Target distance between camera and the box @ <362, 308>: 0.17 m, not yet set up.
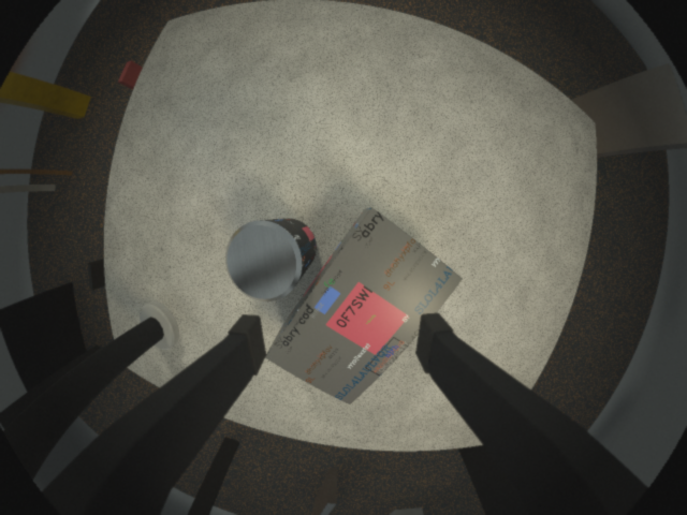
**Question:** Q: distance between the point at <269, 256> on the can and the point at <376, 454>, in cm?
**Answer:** About 194.8 centimetres, straight-line.

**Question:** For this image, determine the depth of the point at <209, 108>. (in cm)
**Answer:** Roughly 27 centimetres from the viewpoint.

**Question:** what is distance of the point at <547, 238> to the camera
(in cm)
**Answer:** Somewhere near 29.8 centimetres.

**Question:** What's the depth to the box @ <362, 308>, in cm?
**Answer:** The depth is 22.5 centimetres.

